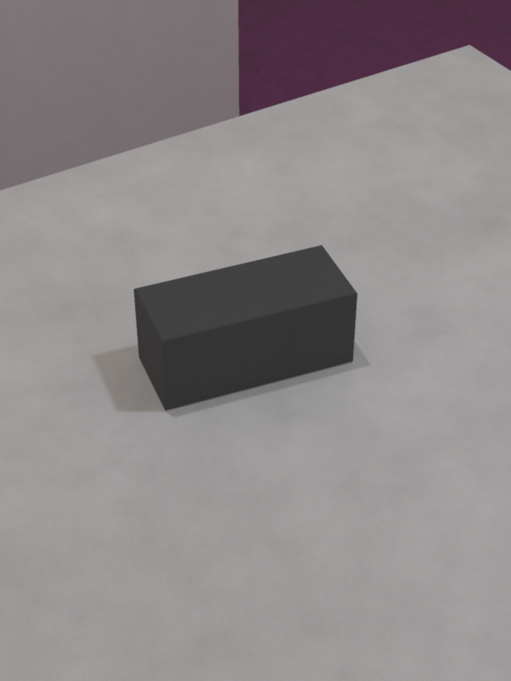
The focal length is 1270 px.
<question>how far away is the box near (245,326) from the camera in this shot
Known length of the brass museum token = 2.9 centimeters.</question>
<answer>It's 63.1 centimeters away.</answer>
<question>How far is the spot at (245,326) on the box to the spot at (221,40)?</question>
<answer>roughly 129.4 centimeters</answer>
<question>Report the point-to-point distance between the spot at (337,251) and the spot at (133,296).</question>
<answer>Roughly 12.5 centimeters in a straight line.</answer>
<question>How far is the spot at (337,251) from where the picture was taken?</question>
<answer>Approximately 75.2 centimeters.</answer>
